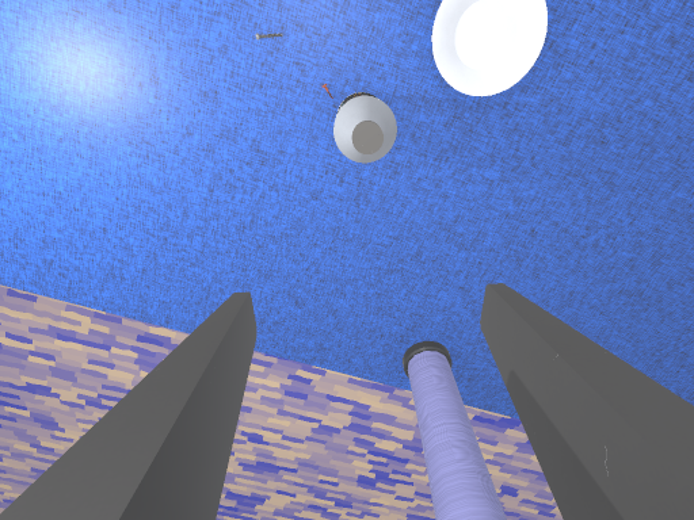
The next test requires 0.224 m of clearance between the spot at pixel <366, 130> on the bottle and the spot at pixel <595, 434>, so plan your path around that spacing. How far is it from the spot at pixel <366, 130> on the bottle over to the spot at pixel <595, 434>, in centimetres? Roughly 32.4cm in a straight line.
